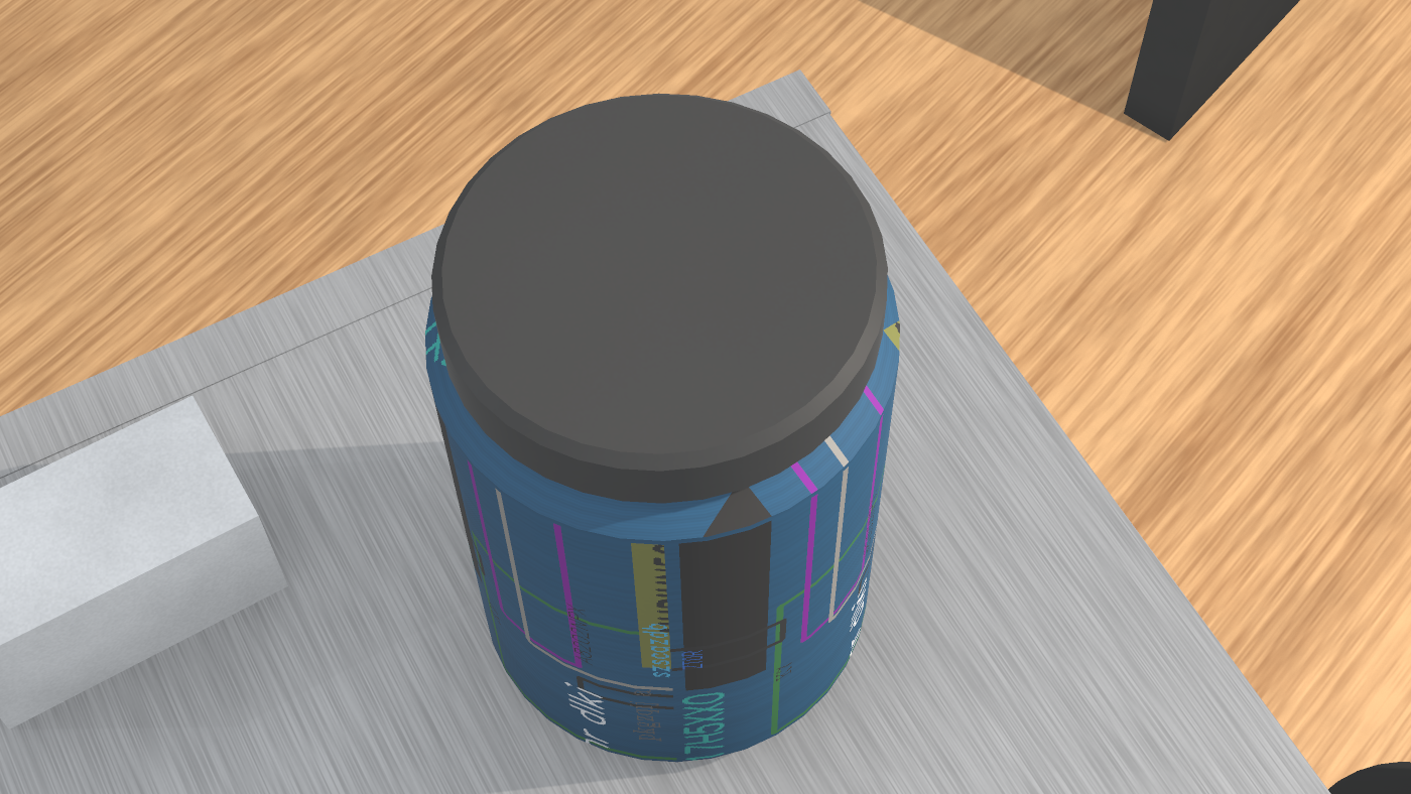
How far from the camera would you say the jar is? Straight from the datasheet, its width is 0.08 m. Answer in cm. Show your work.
Actual size ≈ 8.0 cm (from the question)
Opposite edges: (452, 475), (896, 376)
Size in the image = √((896 − 452)² + (475 − 376)²) = 455 px
Focal length ≈ 2050 px
Depth = focal length × actual size ÷ size in the image = 2050 × 8.0 ÷ 455 = 36.0 cm
